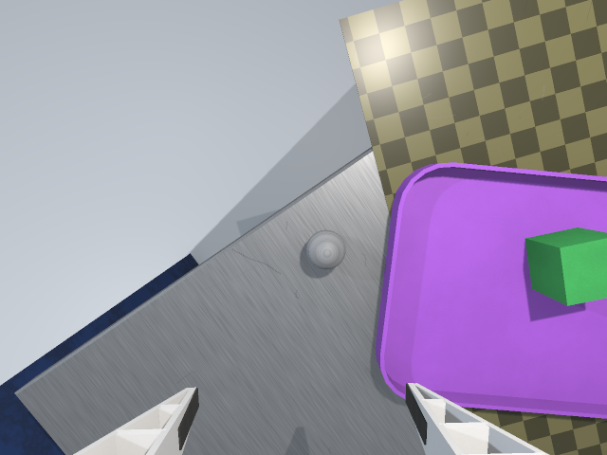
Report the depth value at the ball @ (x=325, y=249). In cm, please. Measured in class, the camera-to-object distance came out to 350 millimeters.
35 centimetres
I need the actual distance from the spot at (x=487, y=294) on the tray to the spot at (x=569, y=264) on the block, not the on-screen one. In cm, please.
7.9 centimetres
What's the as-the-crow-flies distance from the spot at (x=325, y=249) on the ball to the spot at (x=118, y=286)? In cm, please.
153.9 centimetres
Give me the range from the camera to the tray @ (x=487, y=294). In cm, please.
38.9 centimetres
